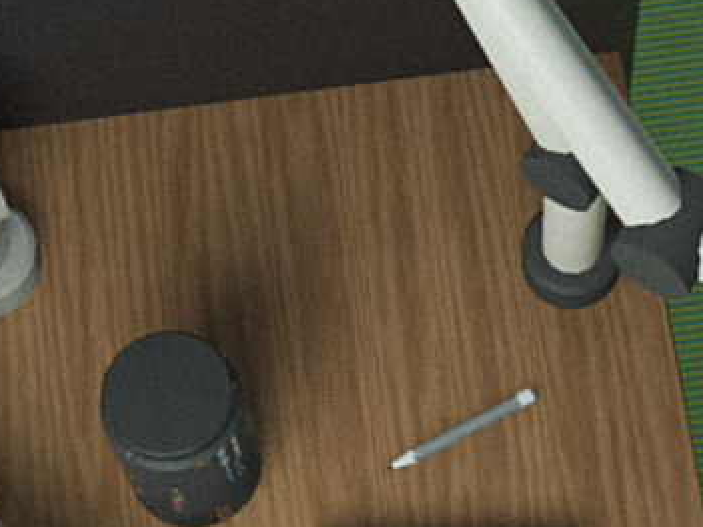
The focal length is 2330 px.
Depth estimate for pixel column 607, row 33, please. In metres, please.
1.7 m

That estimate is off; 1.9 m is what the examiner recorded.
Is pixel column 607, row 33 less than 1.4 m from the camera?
no

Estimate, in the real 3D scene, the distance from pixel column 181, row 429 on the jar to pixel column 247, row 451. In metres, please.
0.1 m

